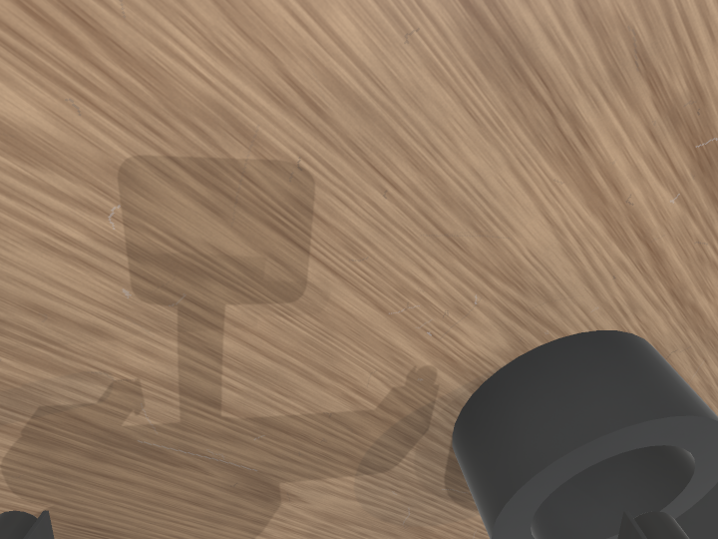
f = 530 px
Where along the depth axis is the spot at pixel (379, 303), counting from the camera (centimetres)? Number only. 20
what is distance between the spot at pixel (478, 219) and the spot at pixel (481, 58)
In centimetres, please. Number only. 5.5
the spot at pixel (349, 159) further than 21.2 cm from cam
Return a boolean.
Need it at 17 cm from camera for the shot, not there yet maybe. false
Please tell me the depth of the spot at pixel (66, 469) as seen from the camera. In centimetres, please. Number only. 21.6
